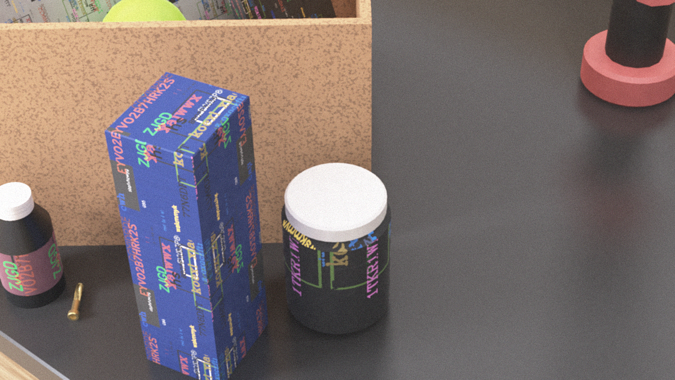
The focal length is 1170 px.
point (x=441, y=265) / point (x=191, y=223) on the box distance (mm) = 277
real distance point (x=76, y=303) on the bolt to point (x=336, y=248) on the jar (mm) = 232
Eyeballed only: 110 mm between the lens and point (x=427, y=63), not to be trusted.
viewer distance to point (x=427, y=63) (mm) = 1199
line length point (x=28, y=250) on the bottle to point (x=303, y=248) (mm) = 220
